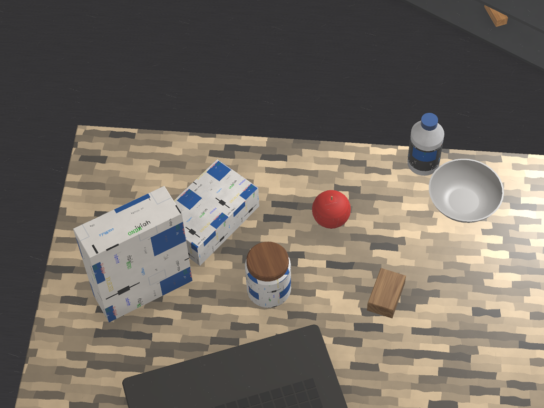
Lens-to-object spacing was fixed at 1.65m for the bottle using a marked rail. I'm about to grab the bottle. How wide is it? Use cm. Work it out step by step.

Distance ≈ 165.0 cm (your figure)
Opposite edges: (410, 141), (441, 146)
Apparent span = sqrt((441 - 410)^2 + (146 - 141)^2) = 31 px
Focal length ≈ 1200 px
True span = distance * apparent span / focal length = 165.0 * 31 / 1200 = 4.3 cm
